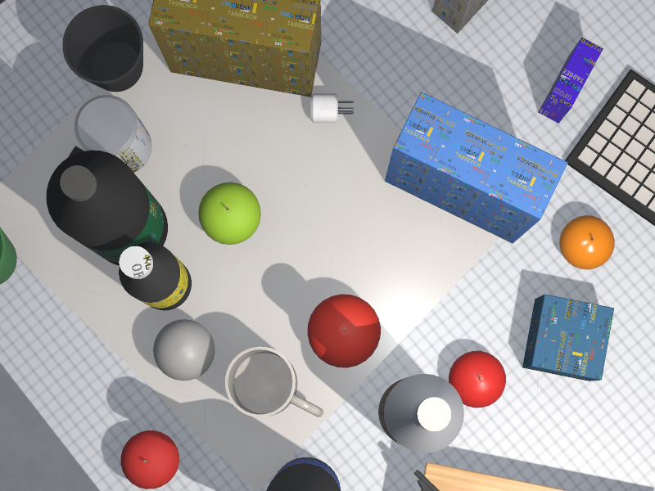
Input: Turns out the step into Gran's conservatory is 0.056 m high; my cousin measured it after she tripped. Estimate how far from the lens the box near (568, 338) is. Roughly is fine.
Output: About 1.4 m from the camera.
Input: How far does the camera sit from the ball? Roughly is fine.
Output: Roughly 1.4 m from the viewpoint.
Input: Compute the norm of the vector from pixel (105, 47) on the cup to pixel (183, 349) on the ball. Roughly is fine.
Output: Approximately 0.4 m.
